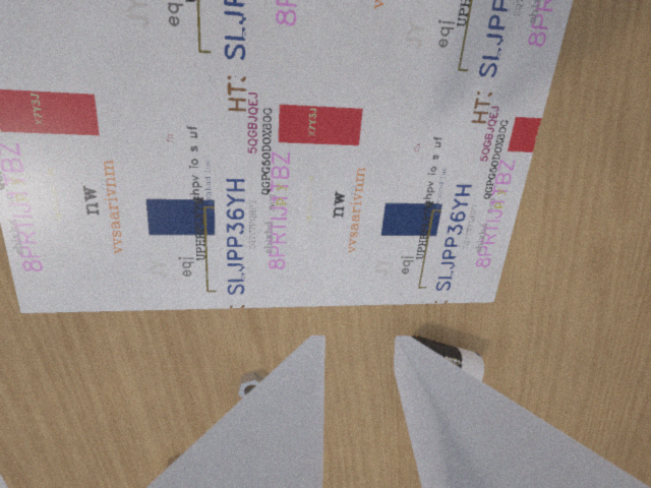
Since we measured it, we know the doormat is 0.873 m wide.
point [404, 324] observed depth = 0.323 m
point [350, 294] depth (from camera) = 0.305 m
